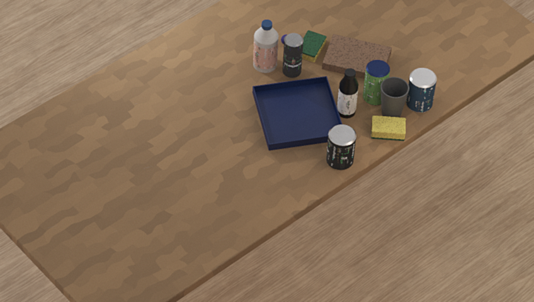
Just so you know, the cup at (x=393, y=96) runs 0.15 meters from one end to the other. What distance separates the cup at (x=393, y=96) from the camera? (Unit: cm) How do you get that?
True size = 15.0 cm (given)
Edges: (394, 77), (394, 116)
Apparent size = 116 − 77 = 39 px
Focal length ≈ 1640 px
Depth = focal length × true size ÷ apparent size = 1640 × 15.0 ÷ 39 = 630.8 cm
